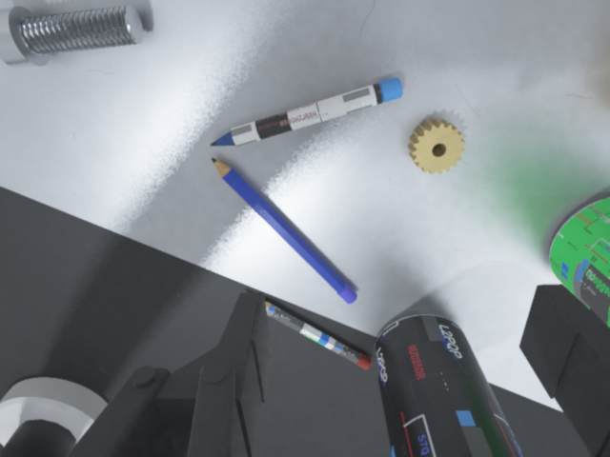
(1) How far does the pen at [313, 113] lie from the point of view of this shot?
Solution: 0.192 m.
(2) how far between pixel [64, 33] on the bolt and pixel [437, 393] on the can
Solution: 0.251 m.
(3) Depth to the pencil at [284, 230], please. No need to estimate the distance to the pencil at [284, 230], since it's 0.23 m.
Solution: 0.23 m.
